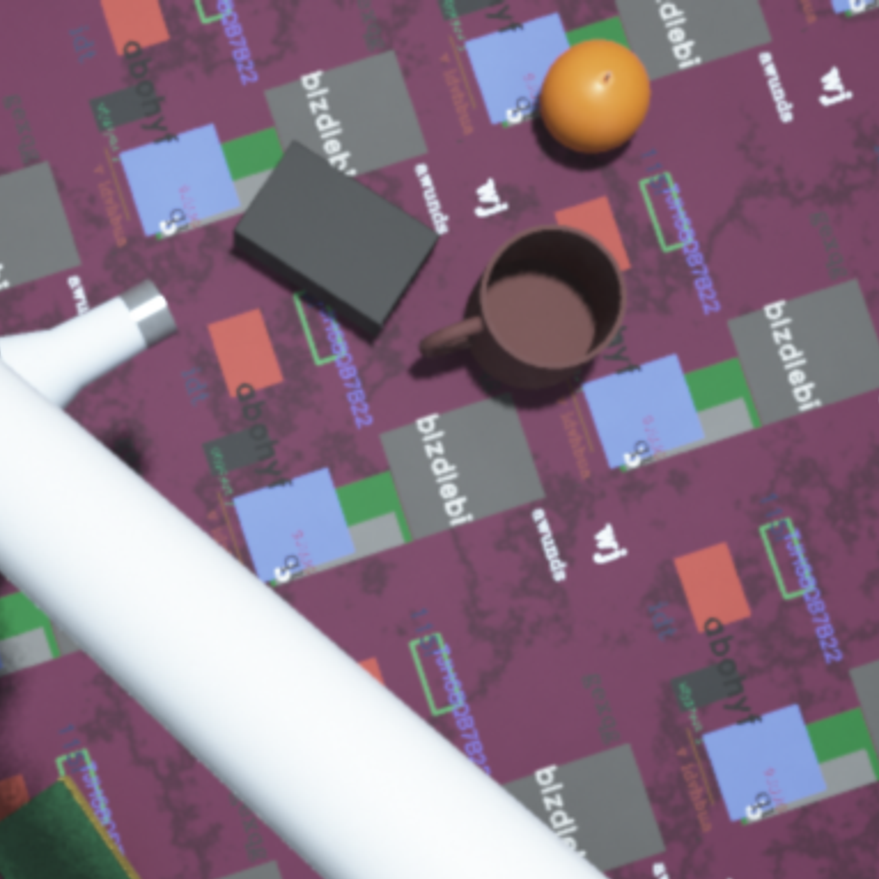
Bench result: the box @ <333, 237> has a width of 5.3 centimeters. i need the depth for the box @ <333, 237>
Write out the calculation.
True size = 5.3 cm, as given
Opposite edges: (301, 288), (366, 188)
Apparent size = sqrt((366 - 301)^2 + (288 - 188)^2) = 119 px
Focal length ≈ 1600 px
Depth = focal length * true size / apparent size = 1600 * 5.3 / 119 = 71.3 cm
